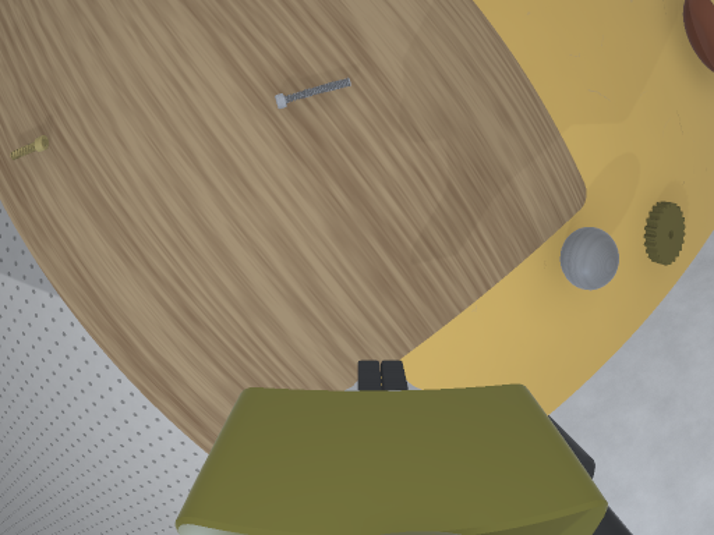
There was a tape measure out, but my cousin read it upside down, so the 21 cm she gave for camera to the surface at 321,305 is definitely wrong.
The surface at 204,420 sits 20.5 cm from the camera.
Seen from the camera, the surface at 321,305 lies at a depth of 19.7 cm.
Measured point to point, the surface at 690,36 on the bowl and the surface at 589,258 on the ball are 26.8 cm apart.
